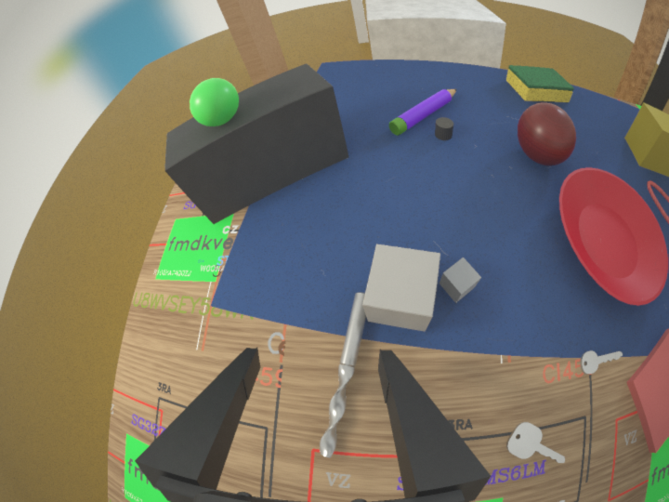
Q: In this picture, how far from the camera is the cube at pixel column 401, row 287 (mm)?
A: Relative to the camera, the cube at pixel column 401, row 287 sits at a depth of 174 mm.
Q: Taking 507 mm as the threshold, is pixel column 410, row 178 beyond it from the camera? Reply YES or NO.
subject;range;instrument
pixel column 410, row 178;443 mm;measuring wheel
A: NO
